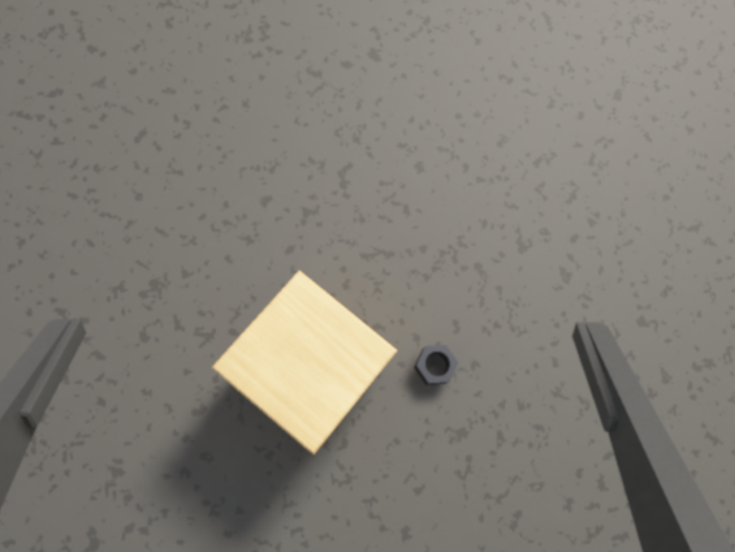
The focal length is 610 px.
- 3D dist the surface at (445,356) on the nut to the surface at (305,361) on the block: 7.4 cm
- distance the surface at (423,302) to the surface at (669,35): 20.8 cm
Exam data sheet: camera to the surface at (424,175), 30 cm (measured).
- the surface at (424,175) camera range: 30 cm
